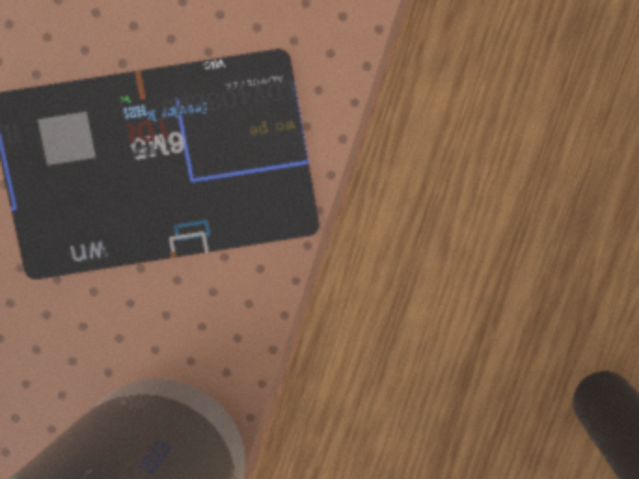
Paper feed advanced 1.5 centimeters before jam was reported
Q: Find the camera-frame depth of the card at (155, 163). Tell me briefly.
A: The card at (155, 163) is at a depth of 24.2 centimeters.
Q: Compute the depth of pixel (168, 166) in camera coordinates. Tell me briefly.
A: Along the camera's viewing axis, pixel (168, 166) is 24.2 centimeters out.
